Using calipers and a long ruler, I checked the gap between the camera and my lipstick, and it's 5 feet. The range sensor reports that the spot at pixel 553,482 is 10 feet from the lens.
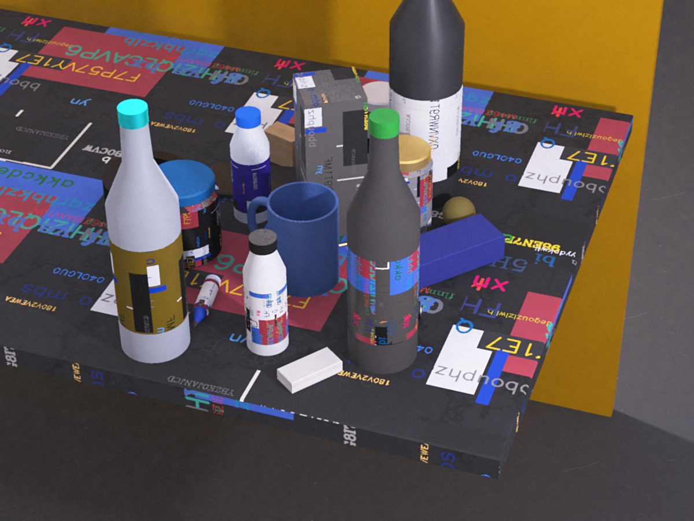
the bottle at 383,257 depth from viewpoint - 7 feet
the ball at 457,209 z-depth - 8 feet
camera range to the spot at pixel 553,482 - 10 feet
